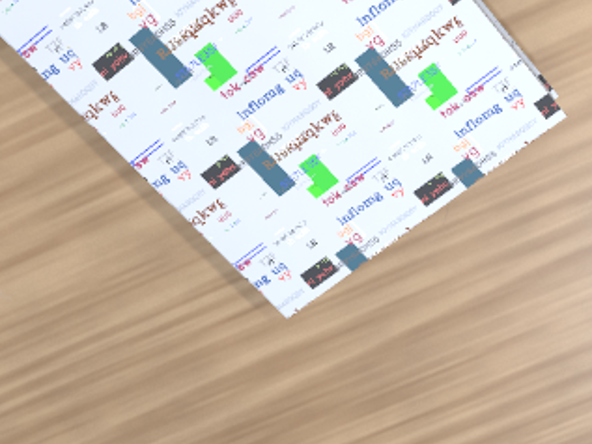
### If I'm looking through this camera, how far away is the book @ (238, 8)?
About 434 millimeters.

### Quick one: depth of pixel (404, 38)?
About 437 millimeters.

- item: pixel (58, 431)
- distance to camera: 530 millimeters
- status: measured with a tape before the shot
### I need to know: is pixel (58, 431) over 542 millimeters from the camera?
No.

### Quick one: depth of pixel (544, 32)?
About 442 millimeters.

